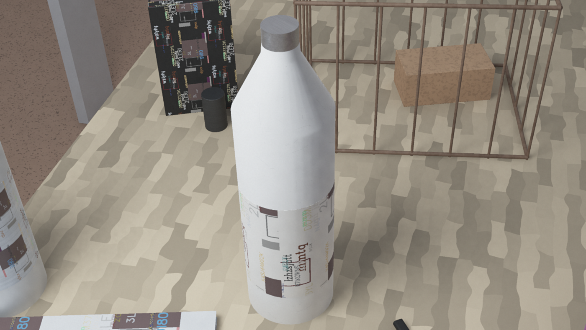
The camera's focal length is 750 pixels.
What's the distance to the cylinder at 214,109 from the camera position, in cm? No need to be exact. around 97 centimetres
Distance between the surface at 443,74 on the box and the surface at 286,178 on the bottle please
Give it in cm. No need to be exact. around 45 centimetres
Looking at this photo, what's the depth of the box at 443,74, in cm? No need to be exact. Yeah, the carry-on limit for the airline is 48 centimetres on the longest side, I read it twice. around 100 centimetres
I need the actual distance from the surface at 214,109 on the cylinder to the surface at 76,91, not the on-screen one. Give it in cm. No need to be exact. around 120 centimetres
